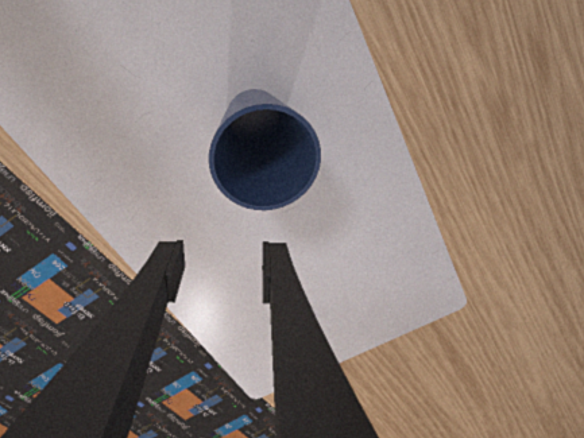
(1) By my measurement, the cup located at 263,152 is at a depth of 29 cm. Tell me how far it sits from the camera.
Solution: The cup located at 263,152 sits 29 cm from the camera.
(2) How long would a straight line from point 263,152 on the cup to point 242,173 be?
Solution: The straight-line distance between point 263,152 on the cup and point 242,173 is 4.1 cm.
